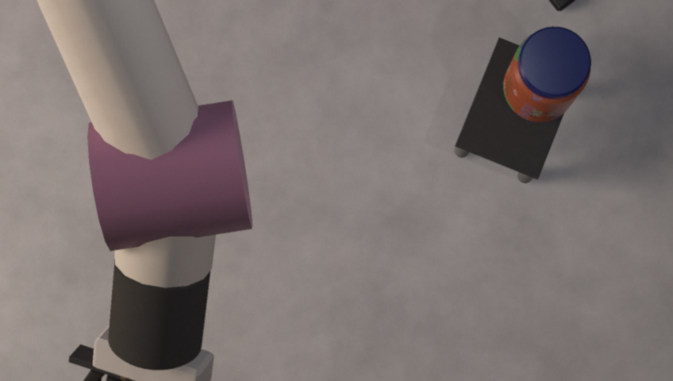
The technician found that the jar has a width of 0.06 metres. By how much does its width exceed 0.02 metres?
That comes to 0.04 metres.
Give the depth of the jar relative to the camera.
The depth is 1.2 metres.
